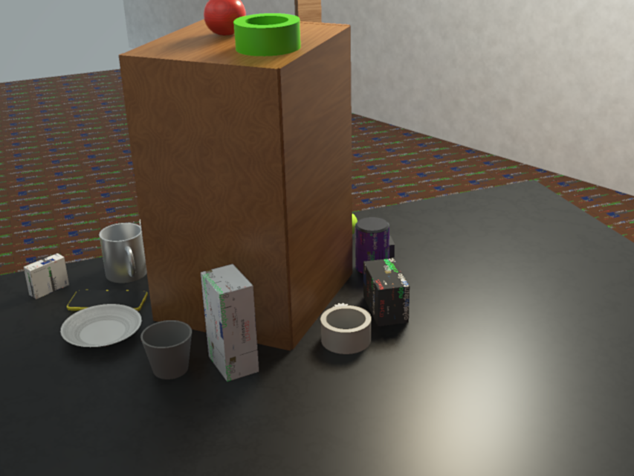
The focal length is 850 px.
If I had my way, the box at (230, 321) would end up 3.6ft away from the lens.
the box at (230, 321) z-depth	4.8ft
